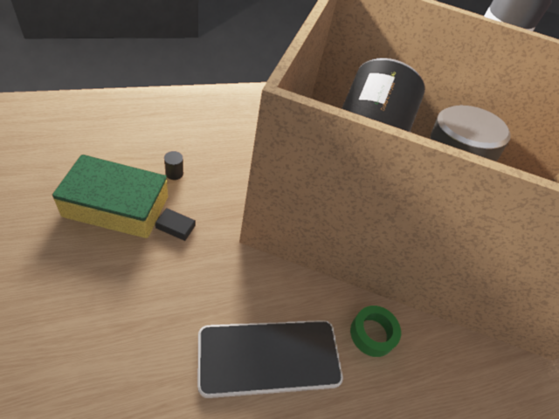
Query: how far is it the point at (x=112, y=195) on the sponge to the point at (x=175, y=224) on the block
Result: Approximately 7.6 cm.
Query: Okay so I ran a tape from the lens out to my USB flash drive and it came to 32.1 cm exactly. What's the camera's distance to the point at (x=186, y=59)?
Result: Approximately 200 cm.
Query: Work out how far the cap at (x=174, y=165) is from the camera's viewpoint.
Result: Approximately 51.8 cm.
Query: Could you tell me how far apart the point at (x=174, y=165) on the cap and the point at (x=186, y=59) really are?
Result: Approximately 165.5 cm.
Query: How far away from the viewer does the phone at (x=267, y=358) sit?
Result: Approximately 41 cm.
